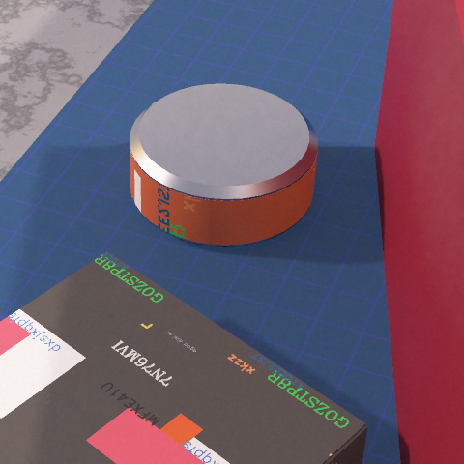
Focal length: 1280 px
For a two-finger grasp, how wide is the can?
8.2 cm

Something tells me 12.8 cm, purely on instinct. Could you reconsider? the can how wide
8.2 cm

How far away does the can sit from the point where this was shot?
55.5 cm

